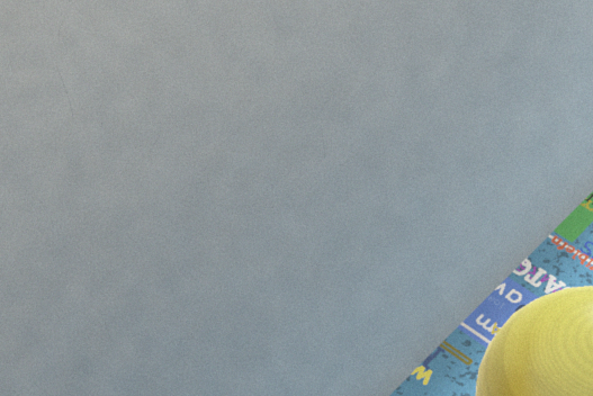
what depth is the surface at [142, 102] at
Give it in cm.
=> 86.1
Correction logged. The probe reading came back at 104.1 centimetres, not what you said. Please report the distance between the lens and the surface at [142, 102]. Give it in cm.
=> 104.1
